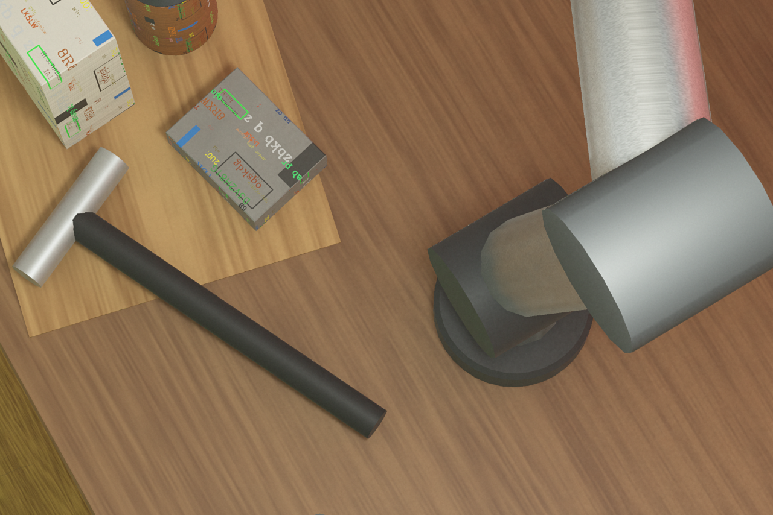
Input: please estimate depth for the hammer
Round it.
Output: 2.1 m
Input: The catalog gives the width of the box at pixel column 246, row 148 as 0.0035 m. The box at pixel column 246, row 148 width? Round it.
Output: I think there's been a mix-up: it looks like 0.1 m, not 0.0035 m.
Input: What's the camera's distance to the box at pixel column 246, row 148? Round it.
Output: 2.1 m
